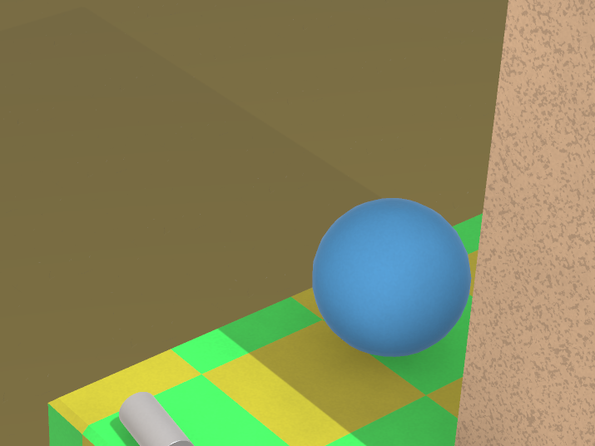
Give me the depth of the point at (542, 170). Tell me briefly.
About 38.4 centimeters from the camera.

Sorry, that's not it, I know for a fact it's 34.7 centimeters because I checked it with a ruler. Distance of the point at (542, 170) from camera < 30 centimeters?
no

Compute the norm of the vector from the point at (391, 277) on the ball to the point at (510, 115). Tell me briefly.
7.8 centimeters

